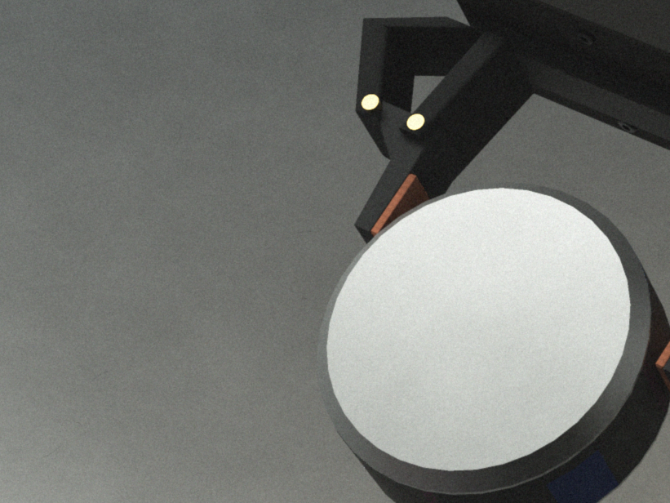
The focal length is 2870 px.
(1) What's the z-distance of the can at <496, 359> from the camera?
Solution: About 0.69 metres
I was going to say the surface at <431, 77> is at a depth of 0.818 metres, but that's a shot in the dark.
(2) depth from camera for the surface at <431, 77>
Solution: About 1.247 metres
